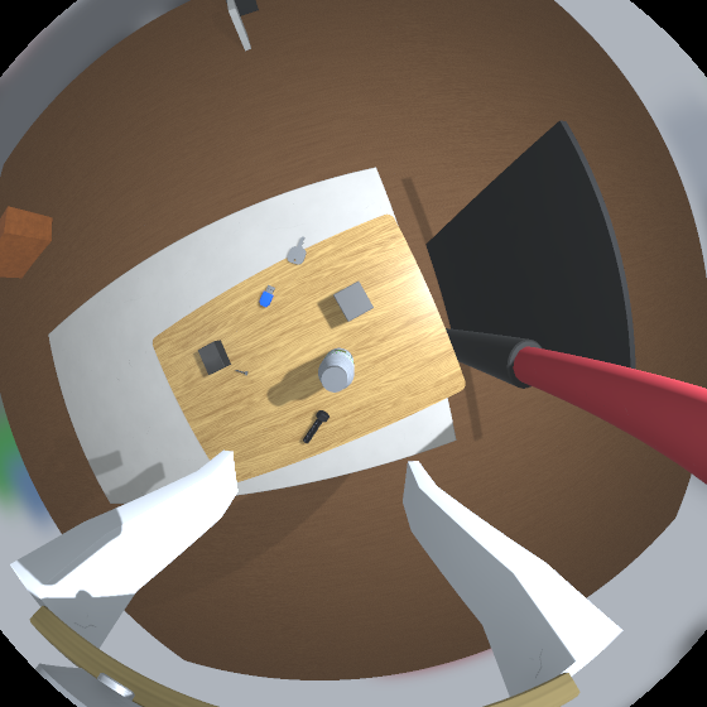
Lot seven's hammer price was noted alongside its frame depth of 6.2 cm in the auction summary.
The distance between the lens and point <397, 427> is 46.6 cm.
